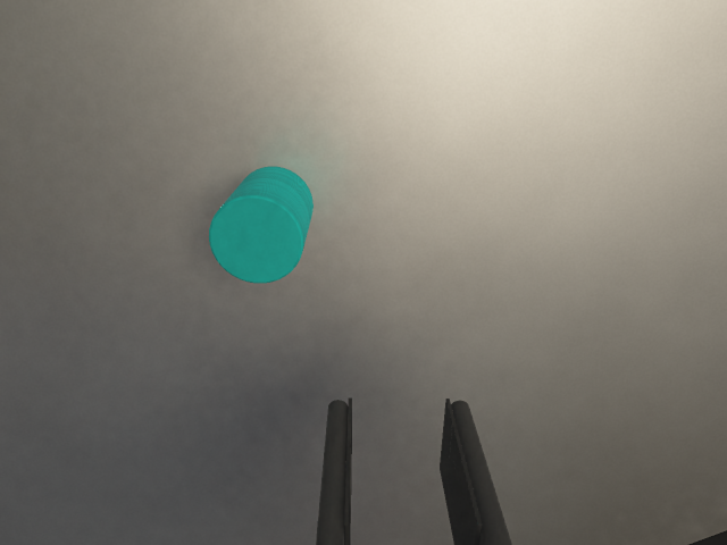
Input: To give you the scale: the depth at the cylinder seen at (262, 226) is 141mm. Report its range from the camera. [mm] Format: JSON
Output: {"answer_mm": 141}
